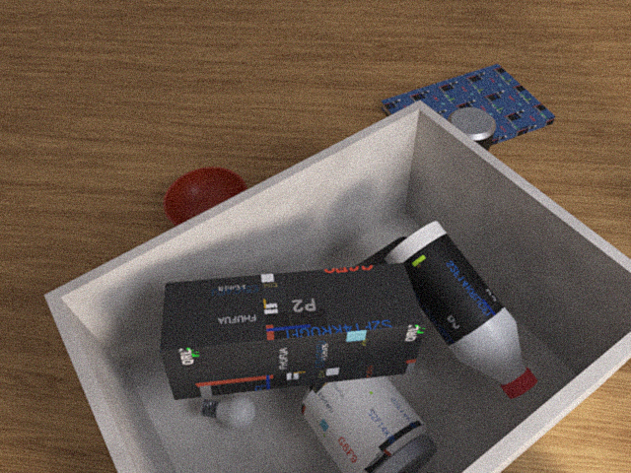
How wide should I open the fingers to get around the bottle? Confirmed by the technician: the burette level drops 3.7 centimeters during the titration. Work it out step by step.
Depth ≈ 46.7 cm
Edges: (440, 334), (494, 295)
Size in pixels = √((494 - 440)² + (334 - 295)²) = 67 px
Focal length ≈ 520 px
True size = depth · size in pixels / focal length = 46.7 · 67 / 520 = 6.0 cm
